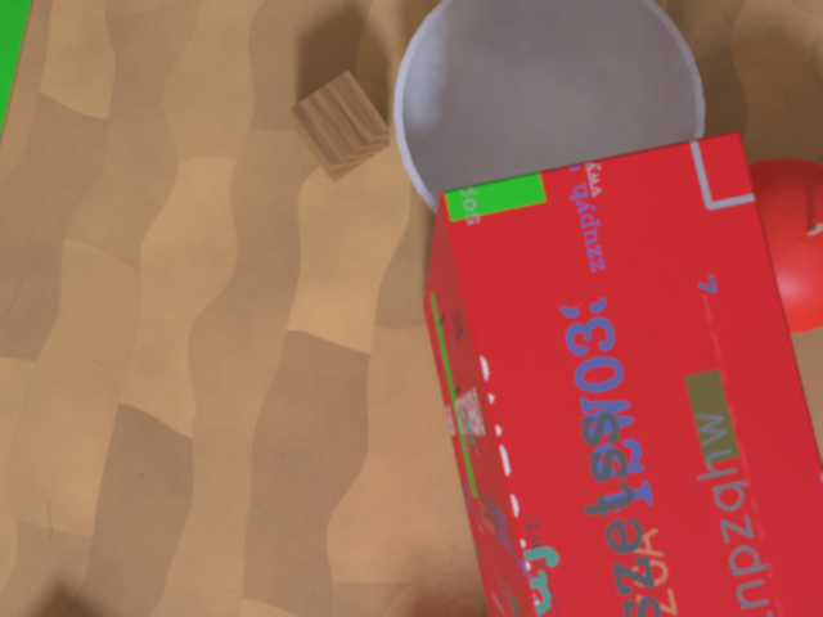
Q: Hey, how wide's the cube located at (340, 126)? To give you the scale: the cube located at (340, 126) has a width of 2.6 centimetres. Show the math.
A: True size ≈ 2.6 cm (given)
So the width is 2.6 cm.
